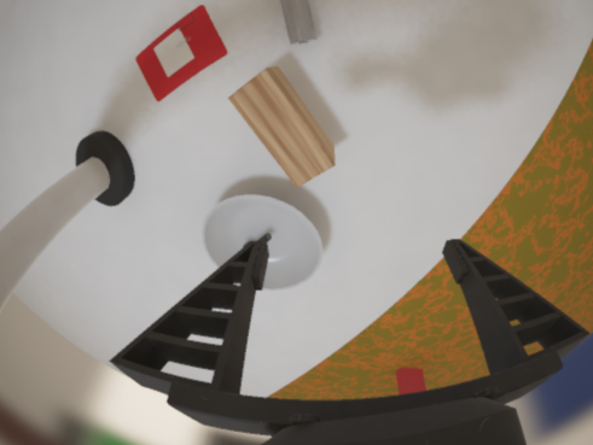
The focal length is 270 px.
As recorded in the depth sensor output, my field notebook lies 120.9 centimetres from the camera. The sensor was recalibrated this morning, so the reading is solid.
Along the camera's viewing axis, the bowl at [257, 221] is 27.3 centimetres out.
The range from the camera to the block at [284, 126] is 17.4 centimetres.
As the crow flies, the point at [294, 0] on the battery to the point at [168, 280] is 37.7 centimetres.
